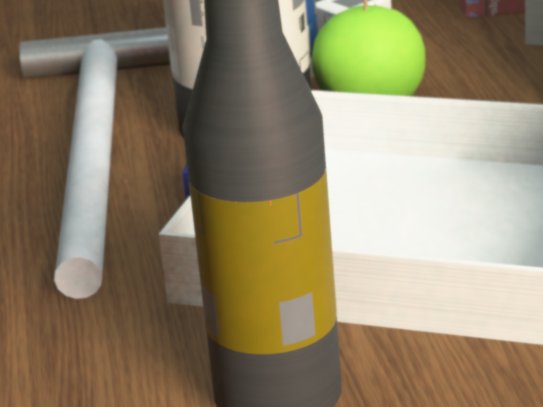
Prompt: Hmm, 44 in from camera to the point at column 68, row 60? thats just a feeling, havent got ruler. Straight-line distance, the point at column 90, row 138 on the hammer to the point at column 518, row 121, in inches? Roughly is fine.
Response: 10

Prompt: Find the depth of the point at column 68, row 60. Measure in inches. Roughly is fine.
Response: 42

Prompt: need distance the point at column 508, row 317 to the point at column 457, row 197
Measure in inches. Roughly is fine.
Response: 6

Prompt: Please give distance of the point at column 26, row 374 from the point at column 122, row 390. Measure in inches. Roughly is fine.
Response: 2

